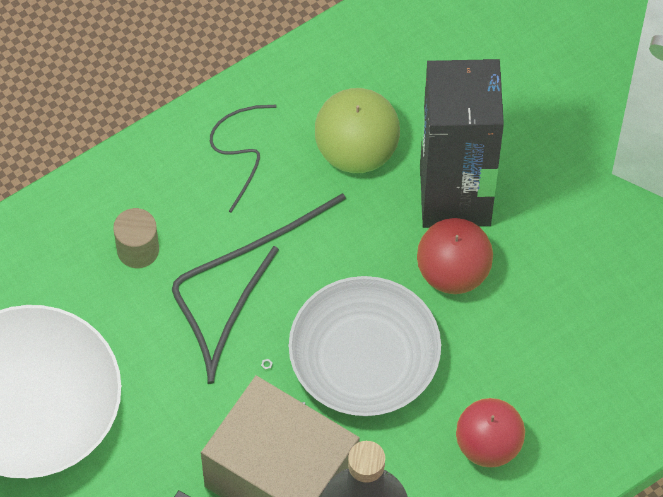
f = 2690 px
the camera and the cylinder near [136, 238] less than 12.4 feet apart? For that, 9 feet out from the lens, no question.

Yep.

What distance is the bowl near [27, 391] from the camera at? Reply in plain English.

8.9 feet.

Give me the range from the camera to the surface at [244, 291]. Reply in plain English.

9.1 feet.

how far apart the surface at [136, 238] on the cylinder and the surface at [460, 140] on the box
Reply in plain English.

It comes to 1.2 feet.

